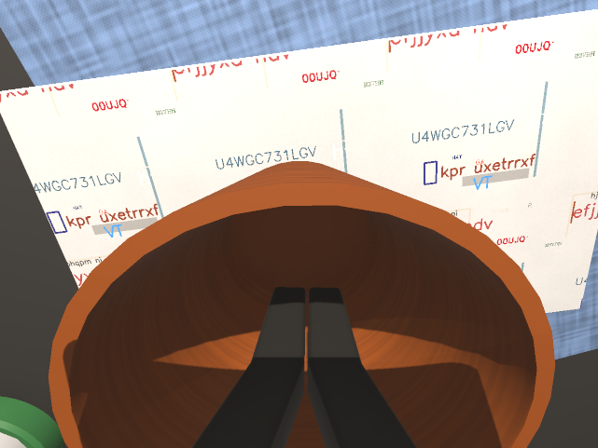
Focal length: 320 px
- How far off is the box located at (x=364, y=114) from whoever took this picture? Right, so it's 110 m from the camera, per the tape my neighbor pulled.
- 110 m can't be right. It looks like about 112 millimetres.
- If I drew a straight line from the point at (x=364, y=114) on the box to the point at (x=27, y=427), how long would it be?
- Roughly 341 millimetres.
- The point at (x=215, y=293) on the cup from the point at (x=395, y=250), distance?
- My estimate is 60 millimetres.
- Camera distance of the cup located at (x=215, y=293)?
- Depth: 109 millimetres.
